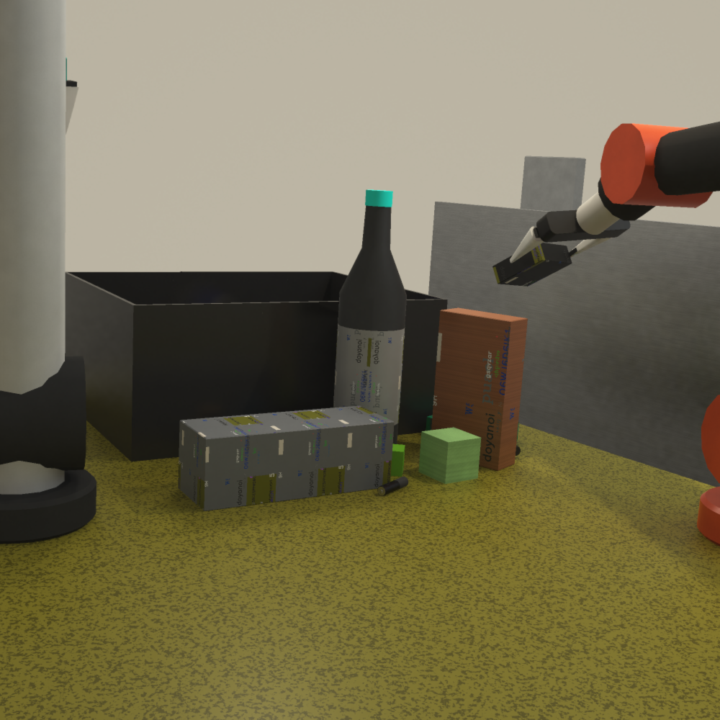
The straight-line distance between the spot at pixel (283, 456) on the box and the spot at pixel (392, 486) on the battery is 12.4 cm.
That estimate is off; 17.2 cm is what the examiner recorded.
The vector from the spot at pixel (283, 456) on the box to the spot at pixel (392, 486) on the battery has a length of 17.2 cm.
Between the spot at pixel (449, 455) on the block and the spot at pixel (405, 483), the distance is 8.1 cm.
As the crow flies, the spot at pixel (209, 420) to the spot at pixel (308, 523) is 21 cm.
